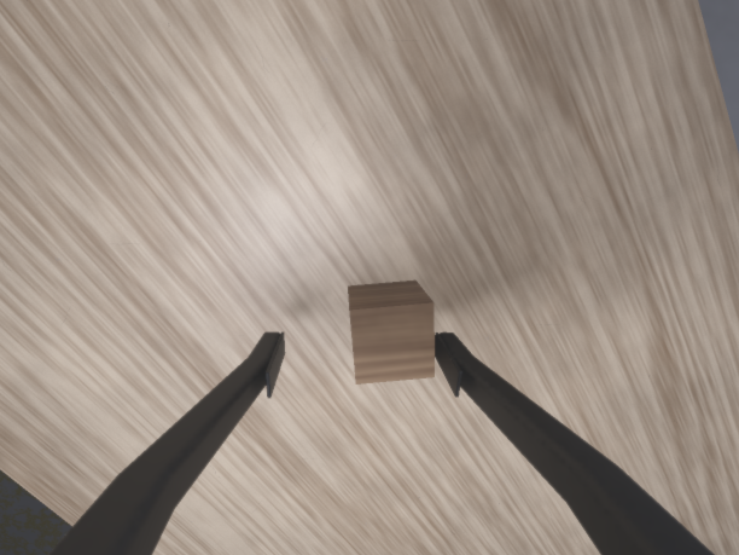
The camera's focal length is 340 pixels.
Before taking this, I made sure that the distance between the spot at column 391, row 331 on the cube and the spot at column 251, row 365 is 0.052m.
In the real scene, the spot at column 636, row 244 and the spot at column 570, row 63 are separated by 0.085m, point to point.
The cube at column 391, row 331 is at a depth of 0.128m.
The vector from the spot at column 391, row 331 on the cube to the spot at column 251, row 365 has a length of 0.052m.
